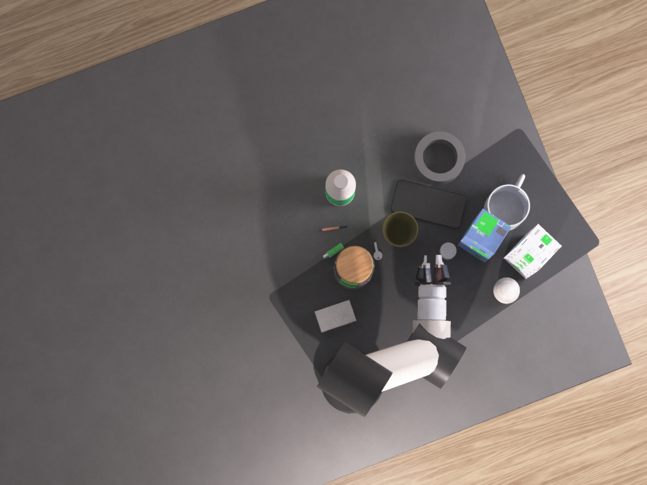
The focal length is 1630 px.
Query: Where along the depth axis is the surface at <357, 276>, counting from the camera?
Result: 11.3ft
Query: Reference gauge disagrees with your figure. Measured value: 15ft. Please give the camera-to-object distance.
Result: 15ft
